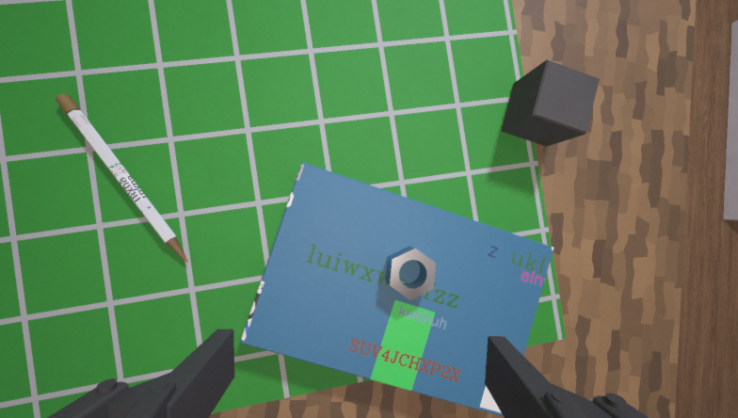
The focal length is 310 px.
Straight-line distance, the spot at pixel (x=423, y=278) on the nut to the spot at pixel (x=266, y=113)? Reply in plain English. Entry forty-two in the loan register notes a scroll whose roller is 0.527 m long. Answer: roughly 0.144 m
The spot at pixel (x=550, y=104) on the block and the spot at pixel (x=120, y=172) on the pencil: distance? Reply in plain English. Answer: roughly 0.262 m
